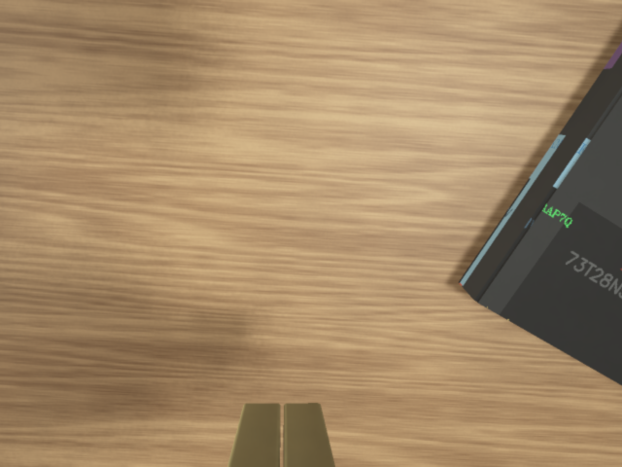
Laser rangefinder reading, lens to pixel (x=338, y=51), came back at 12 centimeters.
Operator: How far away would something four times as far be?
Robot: That would be 48 centimeters.
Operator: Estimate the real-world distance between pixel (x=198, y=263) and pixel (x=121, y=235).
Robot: 1.9 centimeters
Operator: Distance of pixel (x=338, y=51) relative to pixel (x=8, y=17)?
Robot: It comes to 7.3 centimeters.
